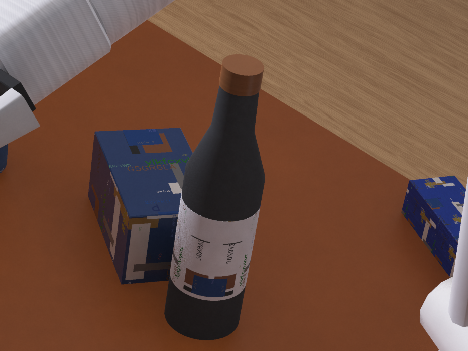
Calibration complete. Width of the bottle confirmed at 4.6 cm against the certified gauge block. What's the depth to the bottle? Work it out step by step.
True size = 4.6 cm (your figure)
Edge pixels: (182, 191), (260, 203)
Size in the image = sqrt((260 - 182)^2 + (203 - 191)^2) = 79 px
Focal length ≈ 1420 px
Depth = focal length * true size / size in the image = 1420 * 4.6 / 79 = 82.7 cm
